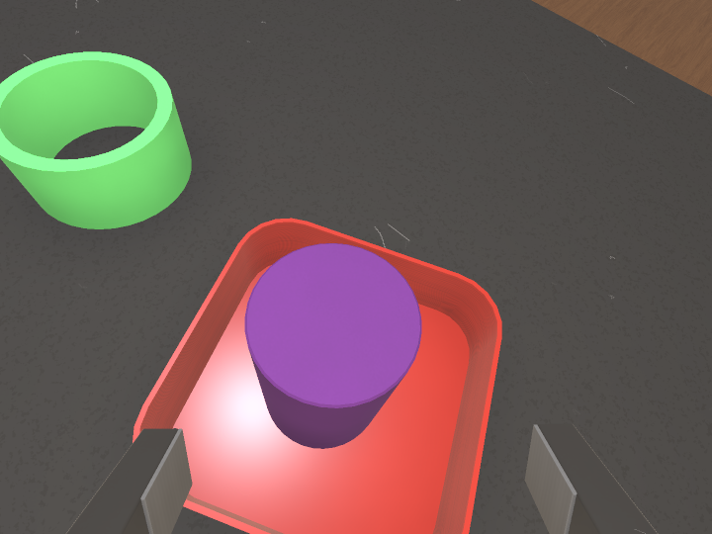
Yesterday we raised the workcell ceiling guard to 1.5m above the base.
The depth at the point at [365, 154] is 0.298m.
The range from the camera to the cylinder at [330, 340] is 0.133m.
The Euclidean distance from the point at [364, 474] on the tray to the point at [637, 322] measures 0.183m.
